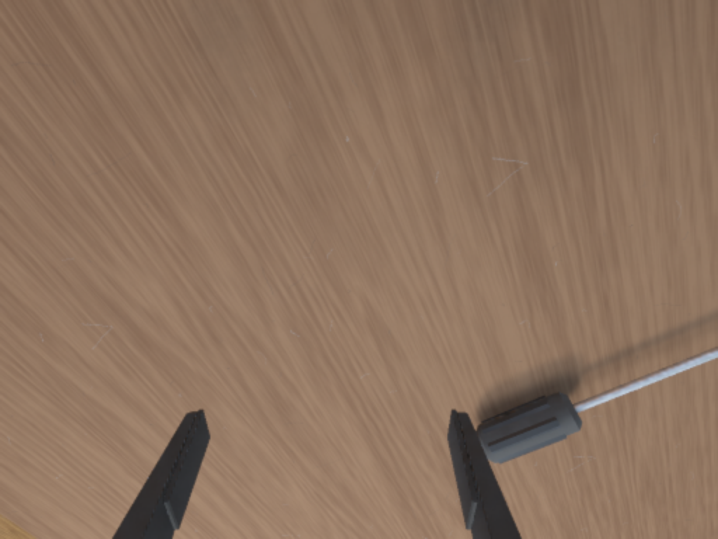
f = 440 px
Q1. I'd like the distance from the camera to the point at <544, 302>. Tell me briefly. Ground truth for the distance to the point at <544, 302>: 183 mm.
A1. 183 mm from the camera.

